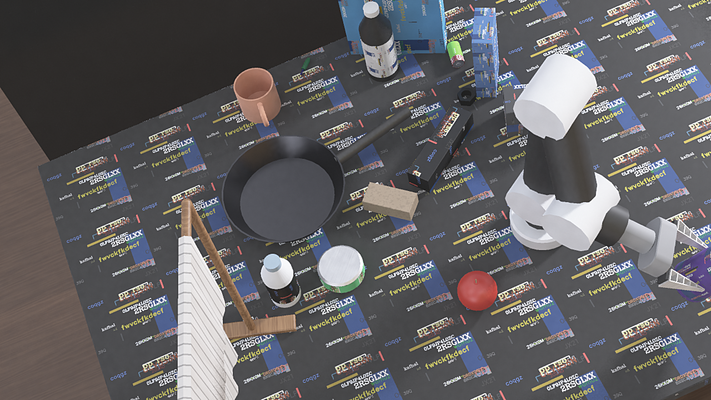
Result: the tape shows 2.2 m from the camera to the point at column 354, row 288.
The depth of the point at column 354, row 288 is 2.2 m.
